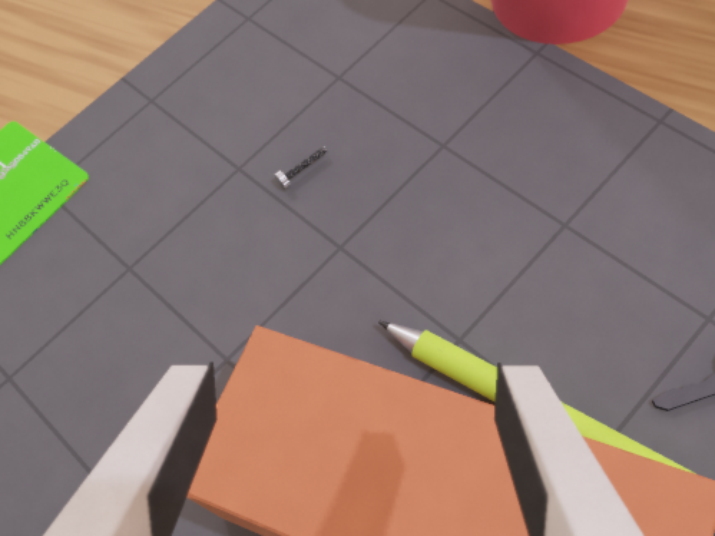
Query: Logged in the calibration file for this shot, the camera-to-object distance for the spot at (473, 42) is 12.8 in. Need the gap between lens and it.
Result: 12.8 in
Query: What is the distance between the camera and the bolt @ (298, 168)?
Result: about 12 in
